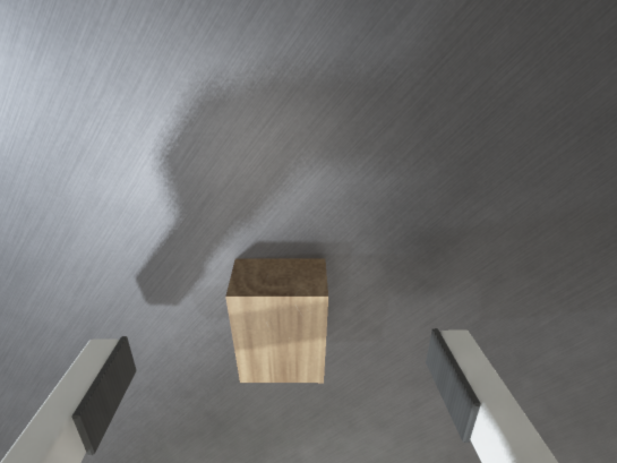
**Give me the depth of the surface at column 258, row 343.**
102 mm

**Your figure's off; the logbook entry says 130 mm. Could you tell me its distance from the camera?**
130 mm

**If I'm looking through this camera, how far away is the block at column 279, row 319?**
123 mm

